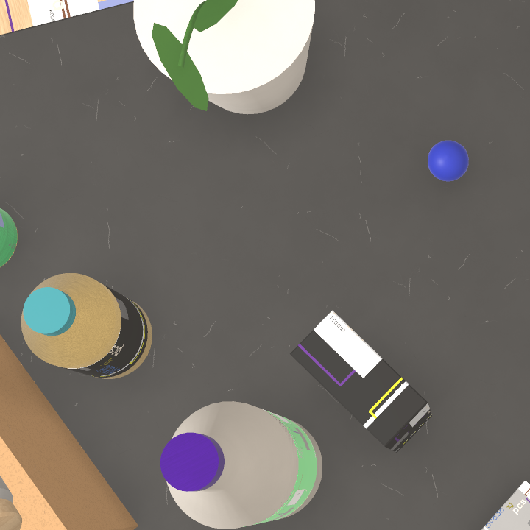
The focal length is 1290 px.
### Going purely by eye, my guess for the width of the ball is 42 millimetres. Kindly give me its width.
30 millimetres

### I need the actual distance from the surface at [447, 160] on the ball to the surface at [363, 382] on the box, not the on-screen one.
231 millimetres

